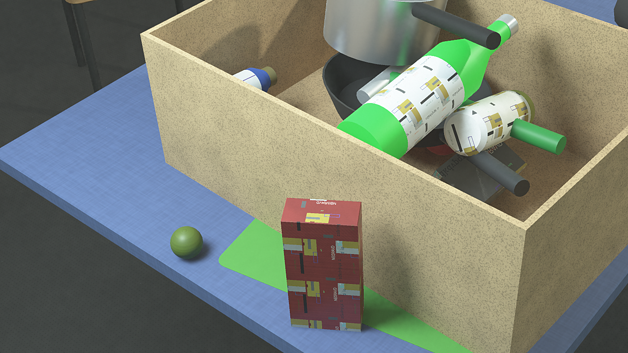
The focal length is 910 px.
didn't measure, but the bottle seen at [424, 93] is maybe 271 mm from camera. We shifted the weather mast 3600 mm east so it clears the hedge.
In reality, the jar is 59 mm wide.
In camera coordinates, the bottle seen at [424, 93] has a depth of 1057 mm.
